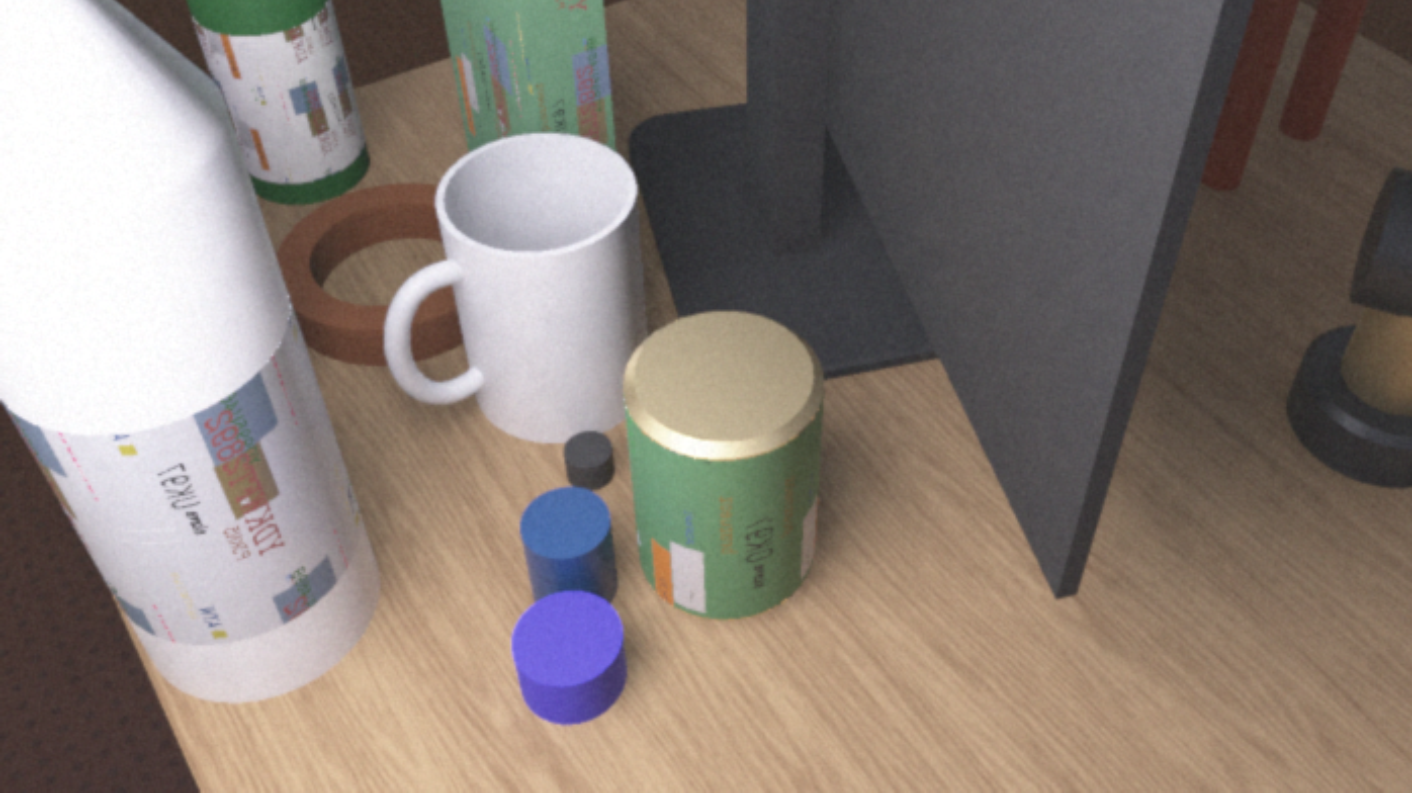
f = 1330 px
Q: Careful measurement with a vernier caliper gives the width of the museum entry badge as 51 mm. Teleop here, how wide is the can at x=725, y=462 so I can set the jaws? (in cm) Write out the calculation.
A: Distance from the camera ~ 49.5 cm
Opposite edges: (632, 466), (818, 466)
Size in the image = 818 - 632 = 186 px
Actual size = distance from the camera * size in the image / focal length = 49.5 * 186 / 1330 = 6.9 cm
